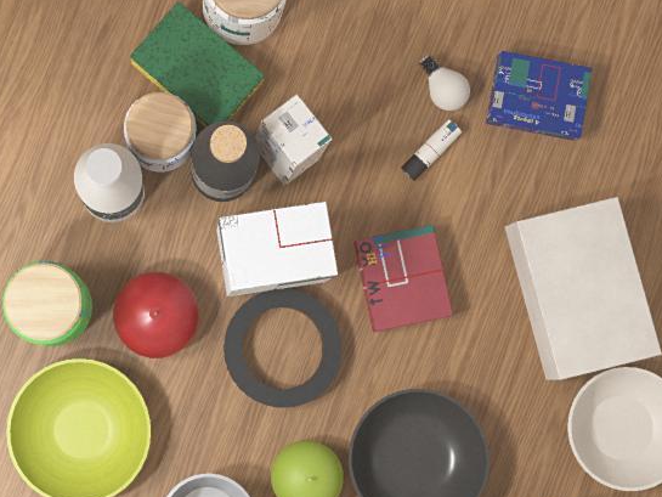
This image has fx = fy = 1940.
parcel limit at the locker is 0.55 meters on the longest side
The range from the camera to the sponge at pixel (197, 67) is 1.8 meters.
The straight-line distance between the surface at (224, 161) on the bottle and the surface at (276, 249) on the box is 0.1 meters.
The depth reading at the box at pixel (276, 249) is 1.7 meters.
